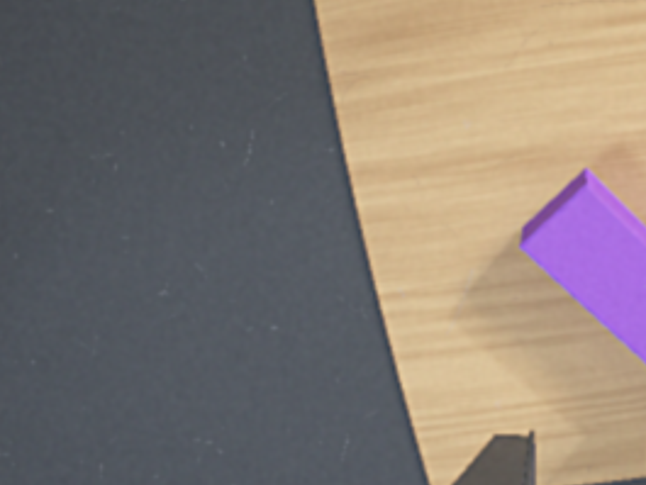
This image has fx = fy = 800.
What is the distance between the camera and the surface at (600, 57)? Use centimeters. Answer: 28.6cm
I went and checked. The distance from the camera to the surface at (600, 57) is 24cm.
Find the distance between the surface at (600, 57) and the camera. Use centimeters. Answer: 24cm
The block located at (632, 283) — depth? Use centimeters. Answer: 24.2cm
